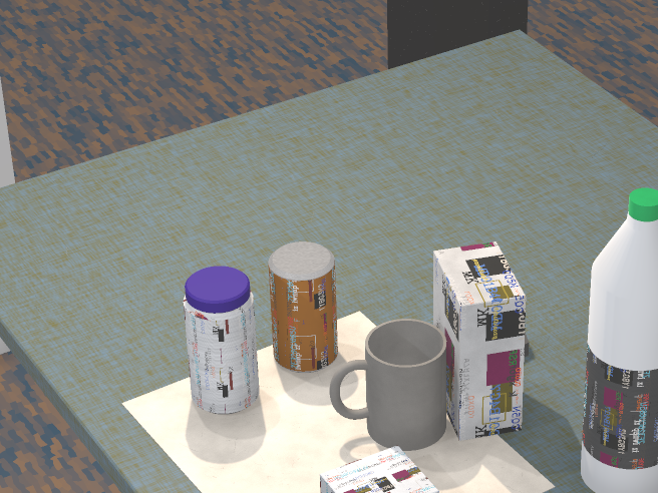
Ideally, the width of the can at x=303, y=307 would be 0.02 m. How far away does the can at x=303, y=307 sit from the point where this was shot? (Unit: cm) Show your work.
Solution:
Real span ≈ 6.4 cm
Edges: (271, 308), (335, 306)
Span in the image = √((335 − 271)² + (308 − 306)²) = 64 px
Focal length ≈ 2050 px
Depth = focal length × real span ÷ span in the image = 2050 × 6.4 ÷ 64 = 205.0 cm
